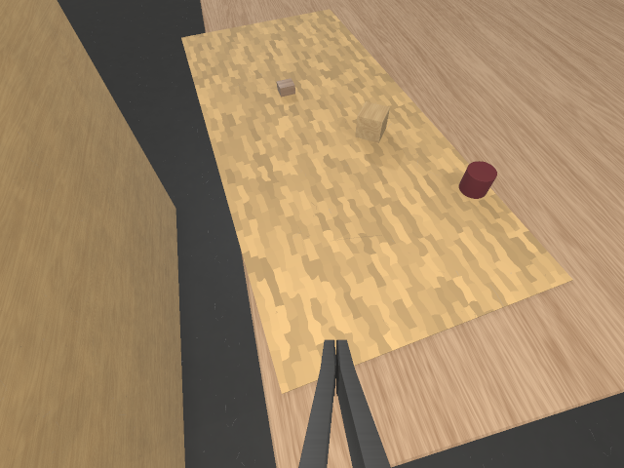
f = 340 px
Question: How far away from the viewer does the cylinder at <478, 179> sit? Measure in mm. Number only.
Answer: 383

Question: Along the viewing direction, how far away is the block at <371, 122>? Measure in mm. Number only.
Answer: 446

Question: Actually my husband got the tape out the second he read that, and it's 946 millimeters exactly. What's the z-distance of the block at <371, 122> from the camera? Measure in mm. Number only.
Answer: 946

